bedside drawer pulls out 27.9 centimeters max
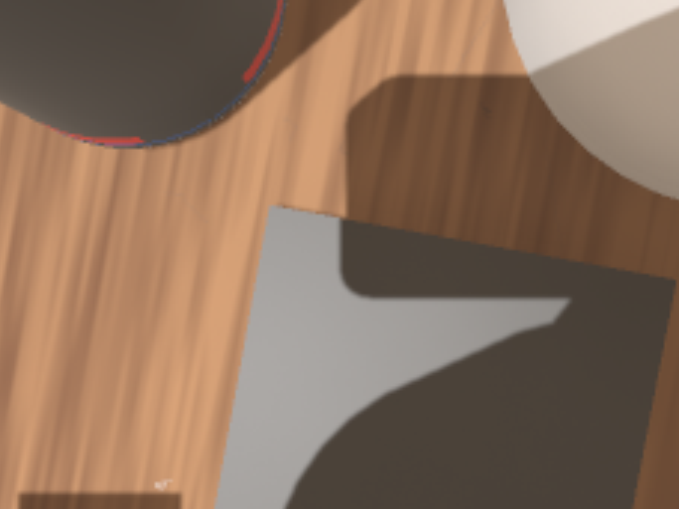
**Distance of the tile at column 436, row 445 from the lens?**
It's 17.9 centimeters away.

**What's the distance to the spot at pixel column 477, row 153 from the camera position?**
It's 18.7 centimeters away.

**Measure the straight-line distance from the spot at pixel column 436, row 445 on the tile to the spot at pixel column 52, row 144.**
That's roughly 8.3 centimeters.

